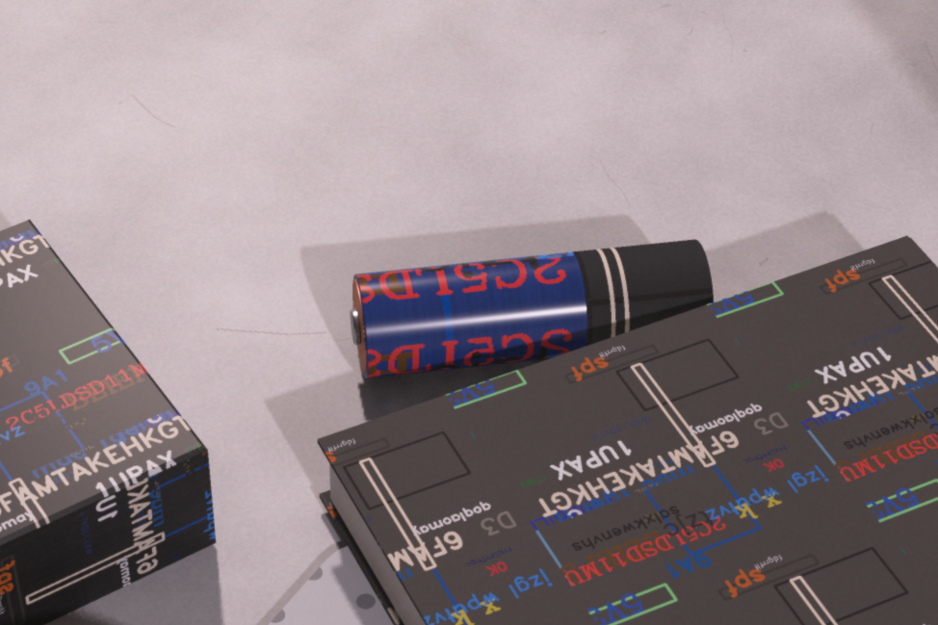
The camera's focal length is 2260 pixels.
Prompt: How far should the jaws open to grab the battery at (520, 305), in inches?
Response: 0.8 inches

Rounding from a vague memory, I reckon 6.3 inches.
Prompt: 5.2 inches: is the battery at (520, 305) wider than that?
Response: Nope

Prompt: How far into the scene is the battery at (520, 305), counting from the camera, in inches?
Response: 17.4 inches

